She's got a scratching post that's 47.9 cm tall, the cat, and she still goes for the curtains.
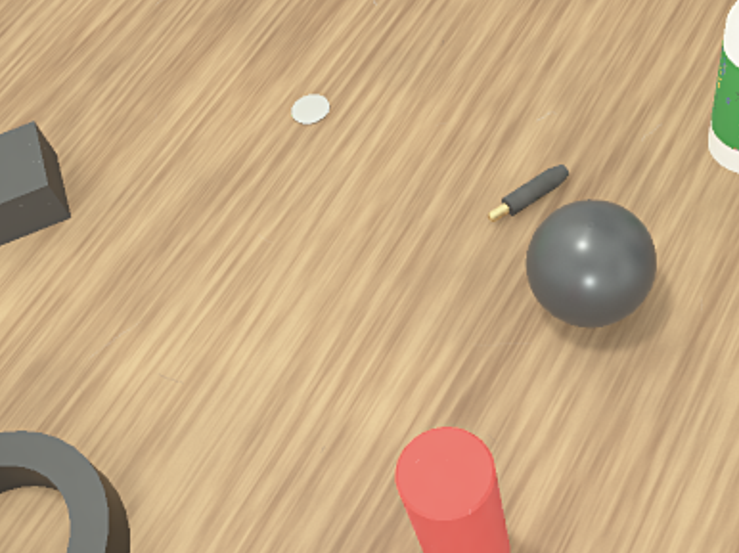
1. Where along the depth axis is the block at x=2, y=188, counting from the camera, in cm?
53
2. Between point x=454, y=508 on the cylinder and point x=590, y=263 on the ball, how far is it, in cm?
13.4
